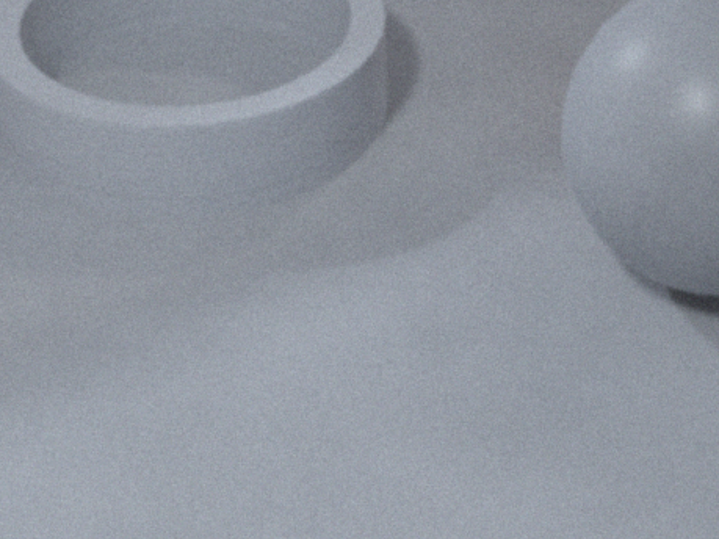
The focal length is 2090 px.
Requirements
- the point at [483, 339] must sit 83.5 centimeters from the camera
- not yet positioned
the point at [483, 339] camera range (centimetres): 42.7
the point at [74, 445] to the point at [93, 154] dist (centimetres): 7.9
